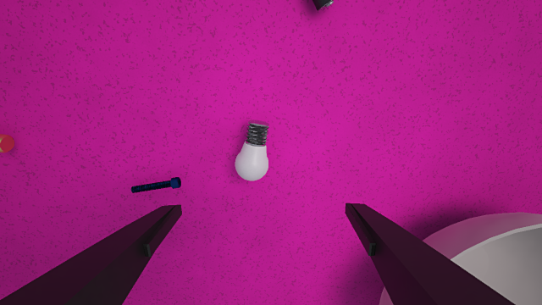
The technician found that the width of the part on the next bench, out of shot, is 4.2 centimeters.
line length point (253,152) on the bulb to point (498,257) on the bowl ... 25 centimeters
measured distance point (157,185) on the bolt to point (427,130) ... 20 centimeters
